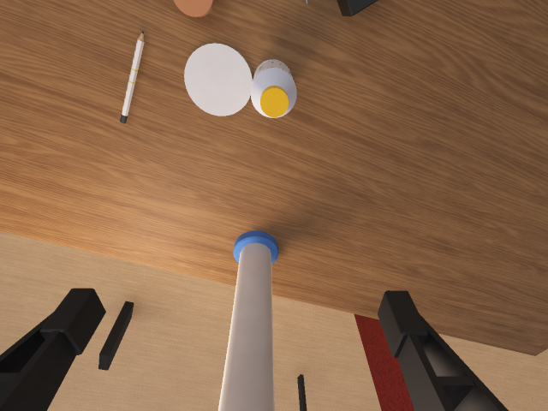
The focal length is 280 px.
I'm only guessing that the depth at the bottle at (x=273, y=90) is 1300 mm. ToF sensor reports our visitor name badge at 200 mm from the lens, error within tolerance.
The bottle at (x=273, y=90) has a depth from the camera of 289 mm.
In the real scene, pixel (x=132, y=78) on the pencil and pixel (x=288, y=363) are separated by 2545 mm, point to point.
